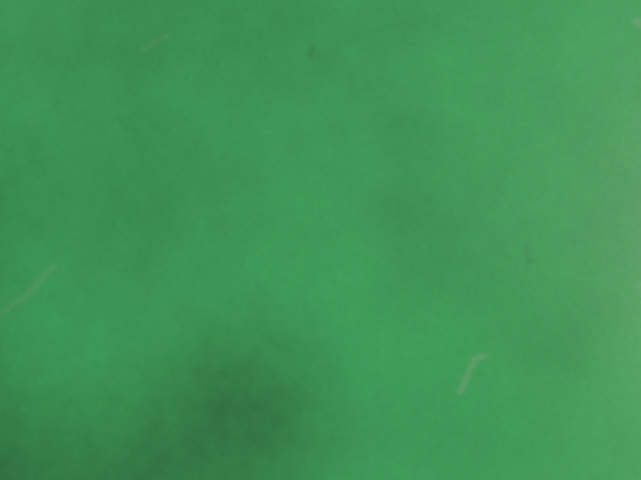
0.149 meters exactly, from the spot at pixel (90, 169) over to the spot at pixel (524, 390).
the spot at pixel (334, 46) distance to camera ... 0.364 meters
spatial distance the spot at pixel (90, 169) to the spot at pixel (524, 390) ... 0.149 meters
